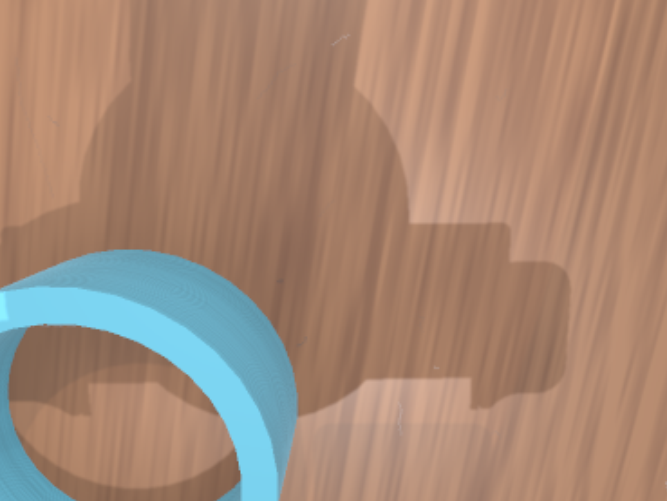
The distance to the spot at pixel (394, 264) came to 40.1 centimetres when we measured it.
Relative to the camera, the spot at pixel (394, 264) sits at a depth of 40.1 centimetres.
